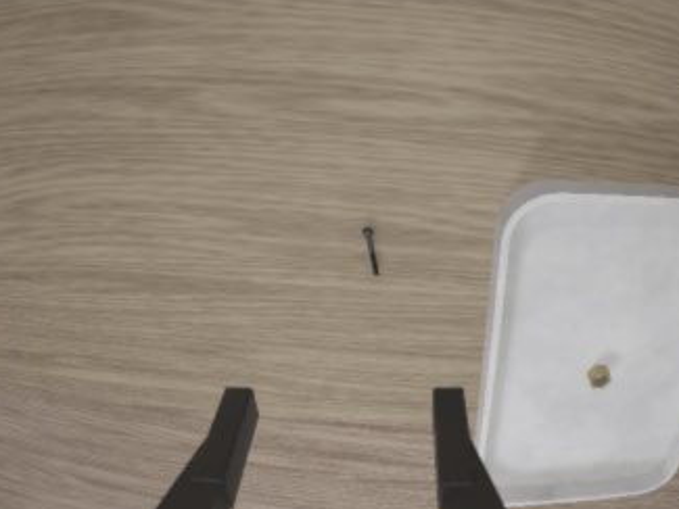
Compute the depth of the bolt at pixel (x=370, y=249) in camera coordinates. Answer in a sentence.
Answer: Measured from the camera, the bolt at pixel (x=370, y=249) is 265 mm away.
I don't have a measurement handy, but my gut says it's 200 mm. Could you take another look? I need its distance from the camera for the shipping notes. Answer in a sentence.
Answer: The distance between the lens and the bolt at pixel (x=370, y=249) is 265 mm.
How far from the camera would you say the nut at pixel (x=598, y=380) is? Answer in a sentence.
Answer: The depth of the nut at pixel (x=598, y=380) is 289 mm.
